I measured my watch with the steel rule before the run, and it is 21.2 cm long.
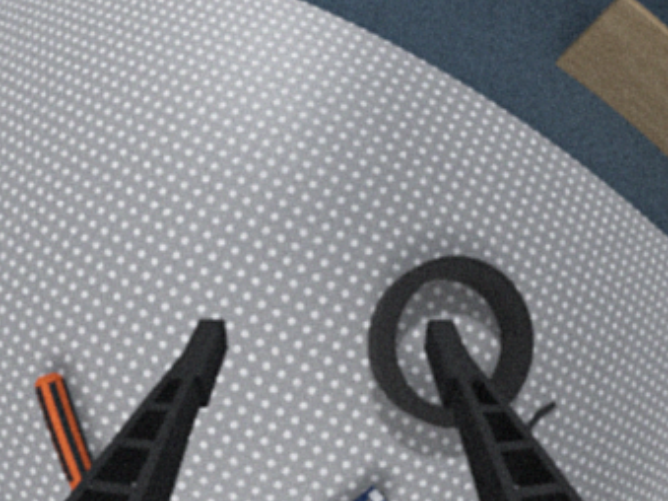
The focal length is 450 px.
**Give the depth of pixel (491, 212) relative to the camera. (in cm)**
28.7 cm

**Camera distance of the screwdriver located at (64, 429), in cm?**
20.7 cm

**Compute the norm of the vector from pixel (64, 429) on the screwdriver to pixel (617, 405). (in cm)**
36.4 cm

